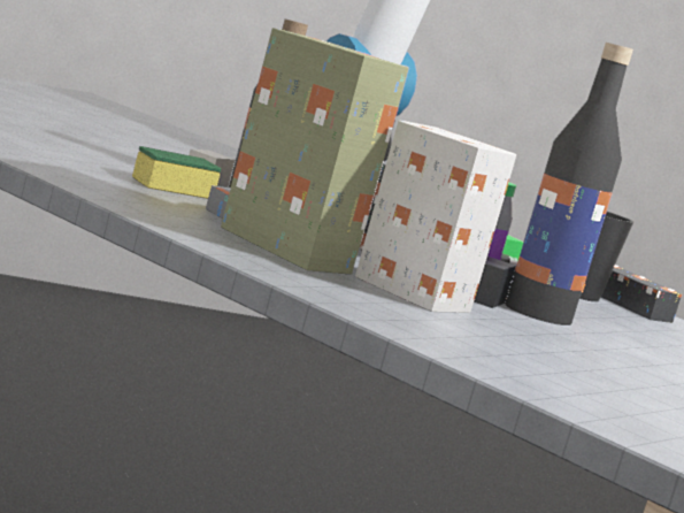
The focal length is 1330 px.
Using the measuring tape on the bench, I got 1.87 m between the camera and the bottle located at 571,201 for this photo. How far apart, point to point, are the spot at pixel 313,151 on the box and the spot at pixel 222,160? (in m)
0.48
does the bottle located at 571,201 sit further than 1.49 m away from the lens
yes
